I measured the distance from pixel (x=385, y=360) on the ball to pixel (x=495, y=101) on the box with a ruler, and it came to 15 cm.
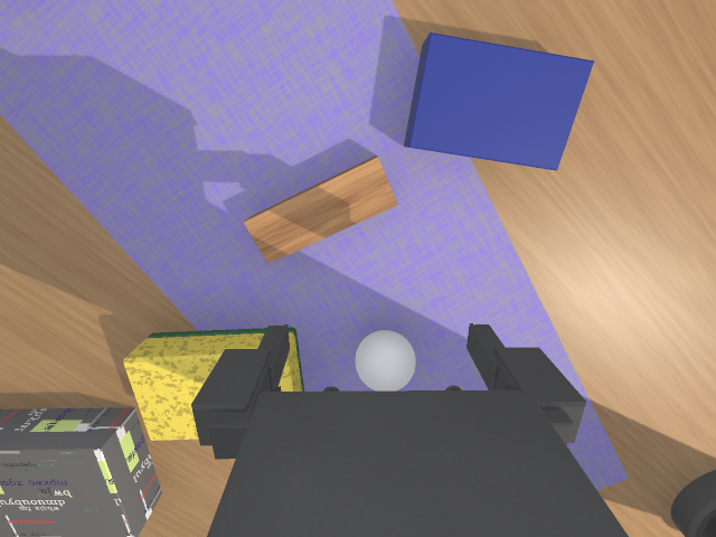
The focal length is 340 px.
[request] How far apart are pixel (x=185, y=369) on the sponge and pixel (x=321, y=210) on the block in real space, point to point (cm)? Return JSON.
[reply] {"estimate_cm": 12.9}
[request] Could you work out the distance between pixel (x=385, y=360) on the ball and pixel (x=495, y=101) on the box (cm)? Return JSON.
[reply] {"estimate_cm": 15}
